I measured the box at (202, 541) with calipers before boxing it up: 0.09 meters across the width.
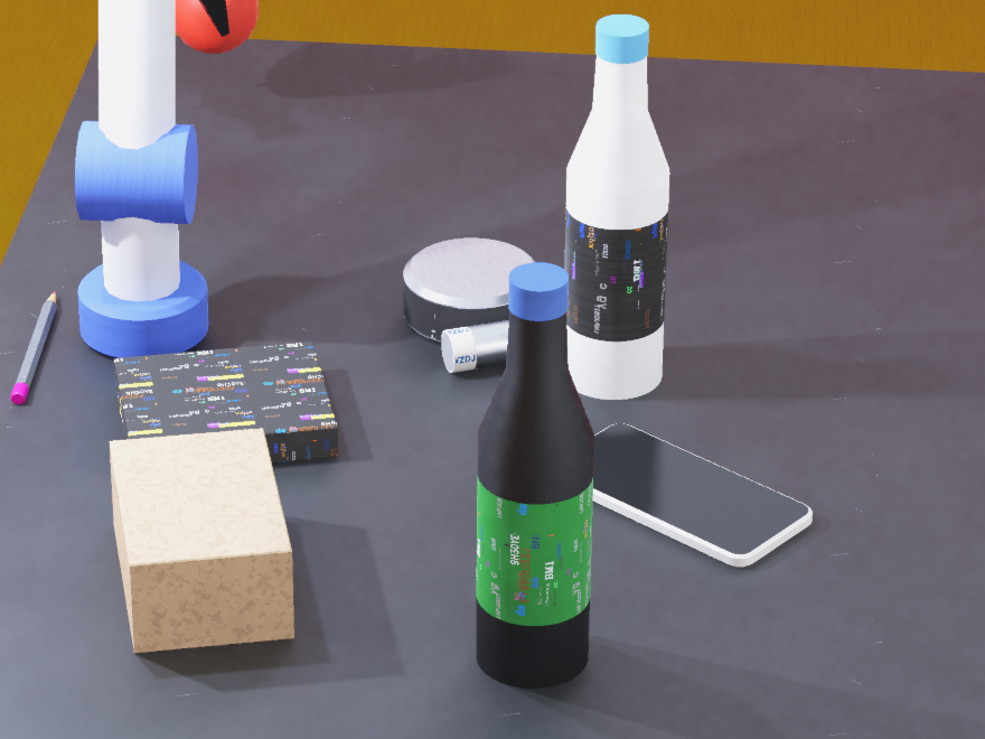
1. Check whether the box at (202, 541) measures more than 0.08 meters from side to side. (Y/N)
Y.
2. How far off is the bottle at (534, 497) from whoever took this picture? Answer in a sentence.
The camera is 1.84 meters from the bottle at (534, 497).
